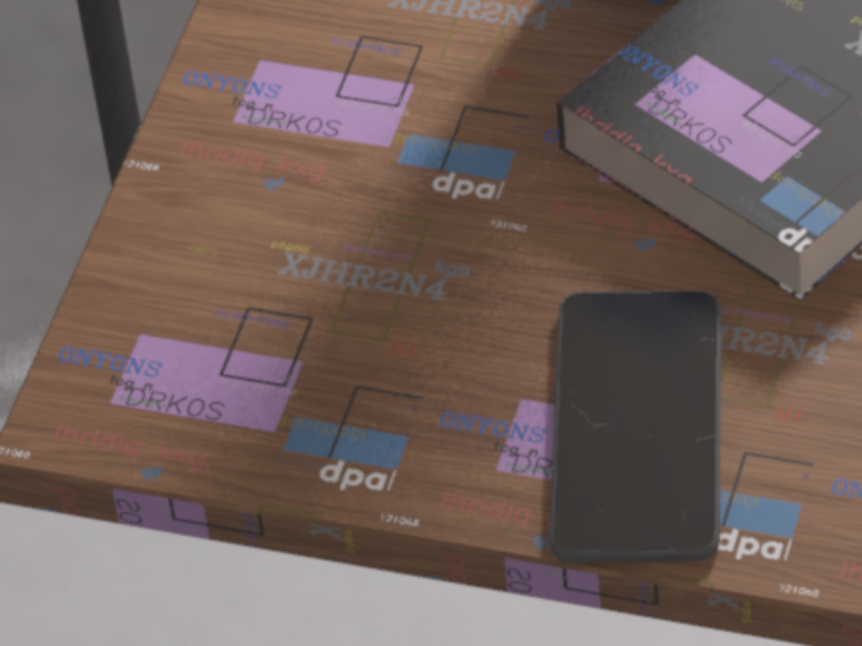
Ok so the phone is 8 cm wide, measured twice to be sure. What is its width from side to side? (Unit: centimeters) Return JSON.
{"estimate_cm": 8}

